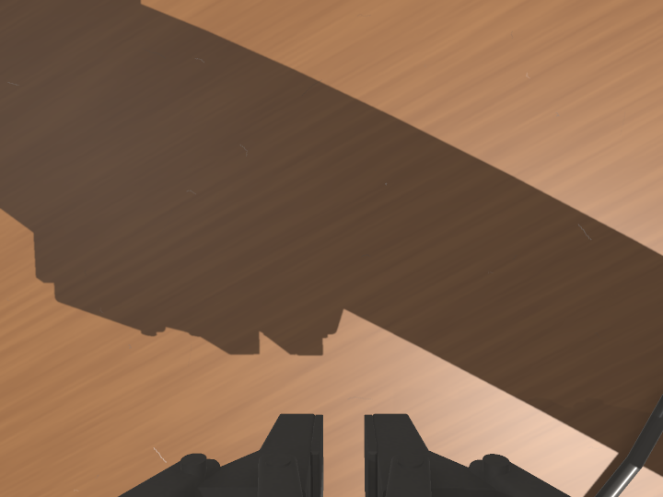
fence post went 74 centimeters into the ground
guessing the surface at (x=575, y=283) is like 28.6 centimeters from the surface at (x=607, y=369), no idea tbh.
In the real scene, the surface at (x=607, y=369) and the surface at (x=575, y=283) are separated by 3 centimeters, point to point.
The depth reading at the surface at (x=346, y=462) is 17.1 centimeters.
